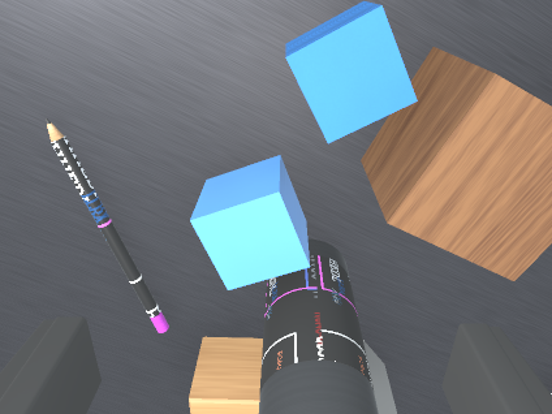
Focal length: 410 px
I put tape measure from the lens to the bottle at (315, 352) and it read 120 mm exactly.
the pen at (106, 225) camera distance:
165 mm
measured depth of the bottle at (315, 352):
120 mm
